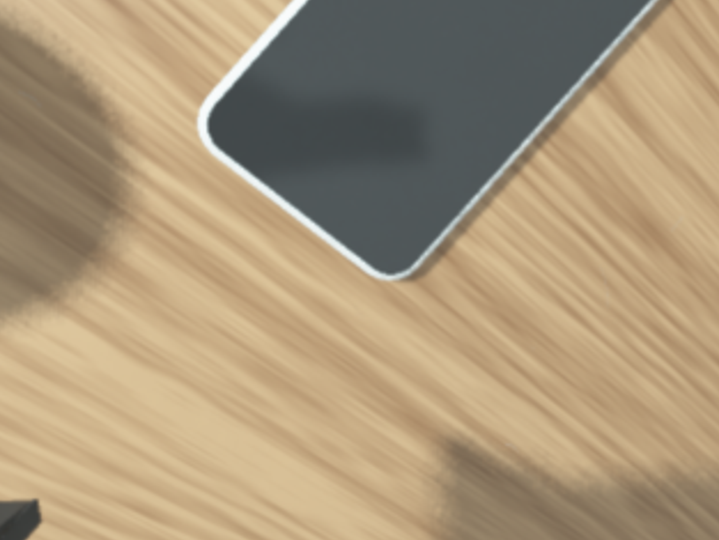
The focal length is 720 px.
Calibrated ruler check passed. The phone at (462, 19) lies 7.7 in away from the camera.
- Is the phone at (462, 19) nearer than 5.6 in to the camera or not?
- No
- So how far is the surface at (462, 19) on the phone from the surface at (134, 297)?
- ~4.8 in
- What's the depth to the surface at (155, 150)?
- ~8.1 in
